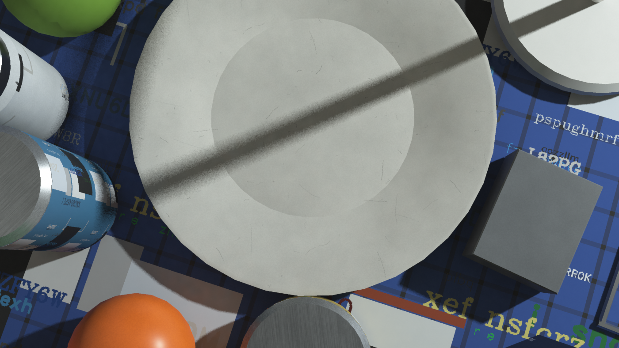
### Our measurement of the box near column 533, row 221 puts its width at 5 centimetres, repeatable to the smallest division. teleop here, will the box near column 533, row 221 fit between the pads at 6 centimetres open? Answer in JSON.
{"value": true}

